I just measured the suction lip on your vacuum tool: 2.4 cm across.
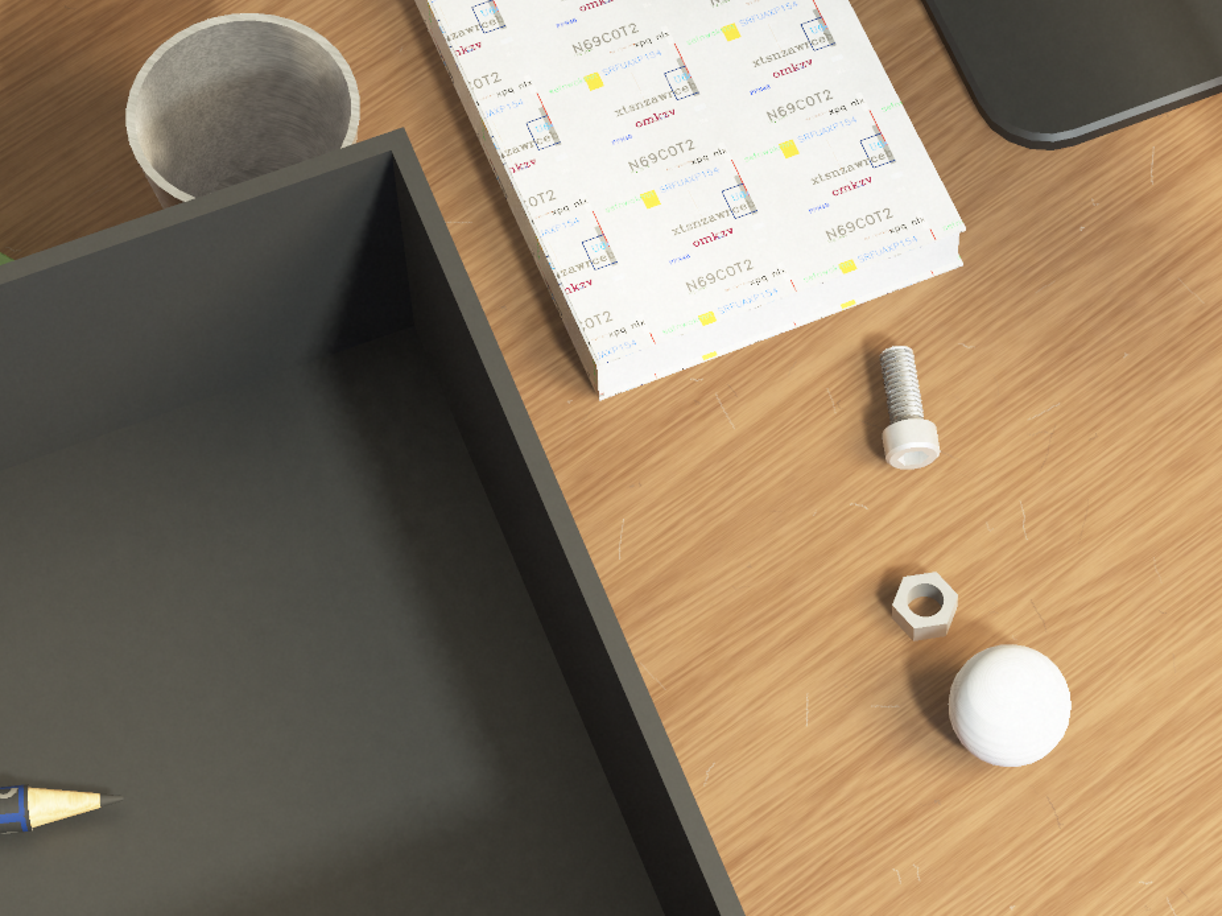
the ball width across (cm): 4
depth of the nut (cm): 155
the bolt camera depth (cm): 158
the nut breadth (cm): 2
